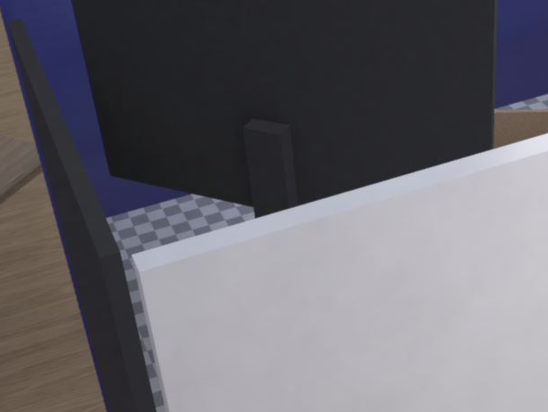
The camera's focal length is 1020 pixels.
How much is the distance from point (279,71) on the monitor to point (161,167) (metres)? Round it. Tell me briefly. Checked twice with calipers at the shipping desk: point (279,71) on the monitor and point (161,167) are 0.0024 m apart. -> About 0.3 m, going by the photo. Is 0.0024 m a typo?
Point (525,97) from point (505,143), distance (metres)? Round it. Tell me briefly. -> approx 0.4 m
